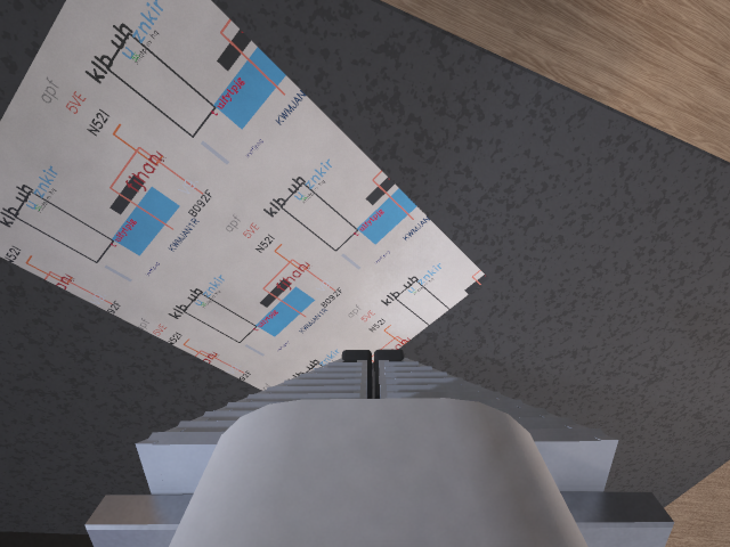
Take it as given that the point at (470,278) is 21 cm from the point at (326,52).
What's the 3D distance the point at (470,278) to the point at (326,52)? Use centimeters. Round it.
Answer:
21
